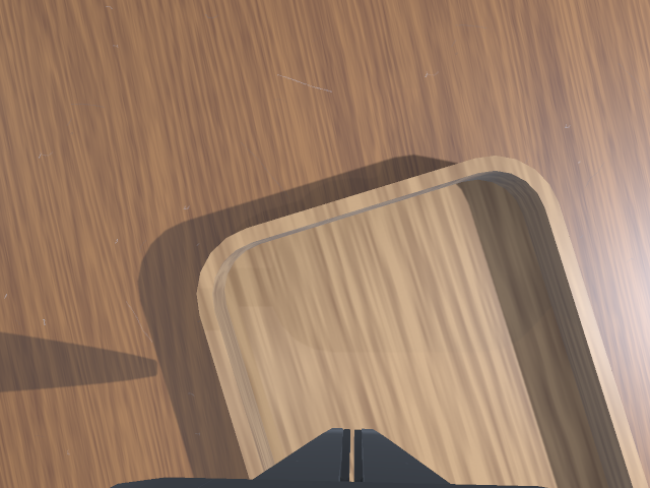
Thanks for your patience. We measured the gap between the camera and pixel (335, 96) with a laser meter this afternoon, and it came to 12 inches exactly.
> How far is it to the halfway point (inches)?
6 inches
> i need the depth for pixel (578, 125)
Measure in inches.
about 11.9 inches
